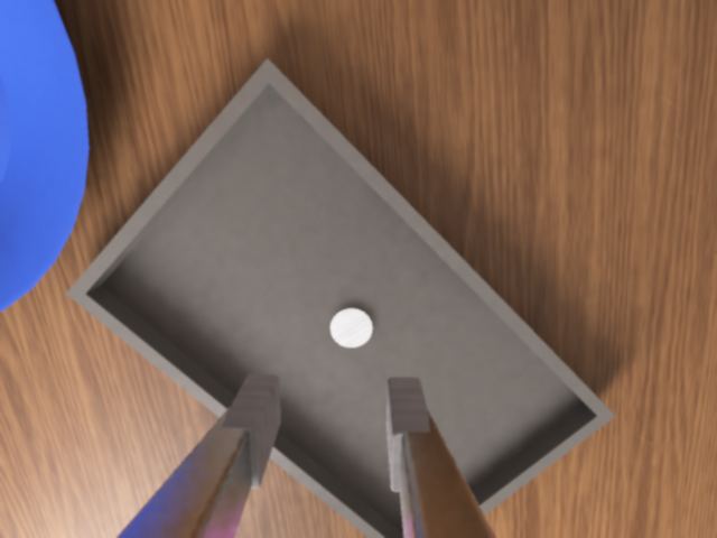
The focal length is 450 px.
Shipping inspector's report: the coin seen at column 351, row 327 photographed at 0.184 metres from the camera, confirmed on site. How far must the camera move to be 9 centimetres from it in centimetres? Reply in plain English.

That comes to 9.4 centimetres.

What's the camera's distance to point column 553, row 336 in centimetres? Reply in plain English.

Depth: 18.9 centimetres.

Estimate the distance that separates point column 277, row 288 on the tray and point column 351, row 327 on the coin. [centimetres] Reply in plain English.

Straight line: 3.4 centimetres.

